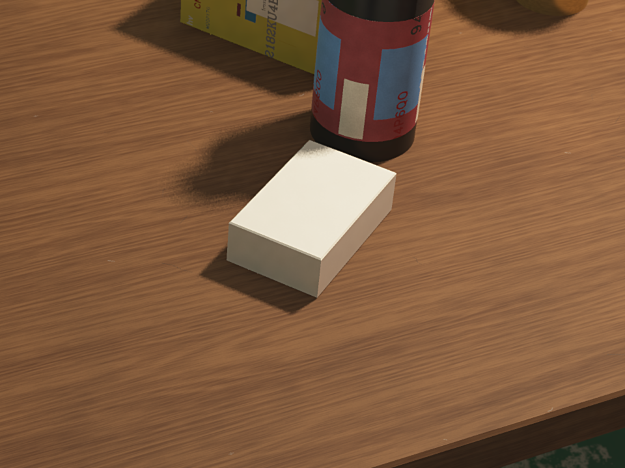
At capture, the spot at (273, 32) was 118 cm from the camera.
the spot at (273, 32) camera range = 118 cm
